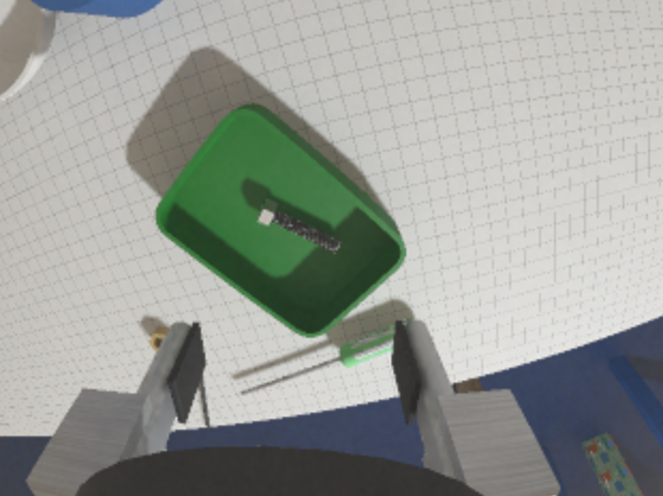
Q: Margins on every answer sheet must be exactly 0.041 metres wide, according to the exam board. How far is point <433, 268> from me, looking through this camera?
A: 0.246 metres.
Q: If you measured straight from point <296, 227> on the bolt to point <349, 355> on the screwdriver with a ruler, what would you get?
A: 0.09 metres.
